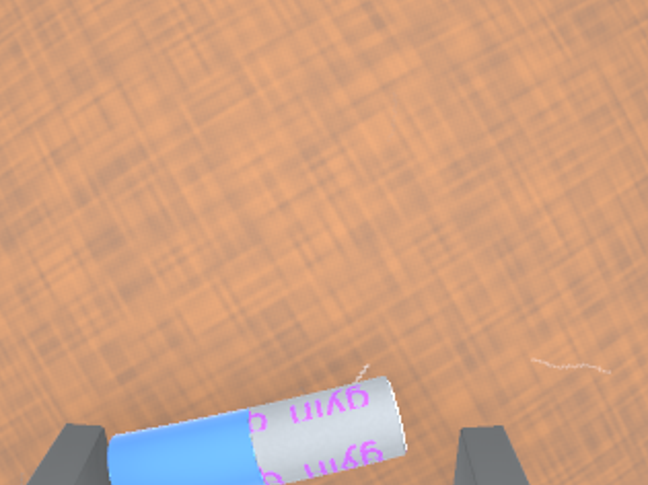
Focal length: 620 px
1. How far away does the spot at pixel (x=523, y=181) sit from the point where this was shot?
Roughly 0.11 m.
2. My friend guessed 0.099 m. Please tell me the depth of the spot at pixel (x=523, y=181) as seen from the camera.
That's 0.11 m.
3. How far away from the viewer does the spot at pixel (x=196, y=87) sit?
It's roughly 0.108 m from the lens.
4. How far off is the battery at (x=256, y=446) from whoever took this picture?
0.095 m from the camera.
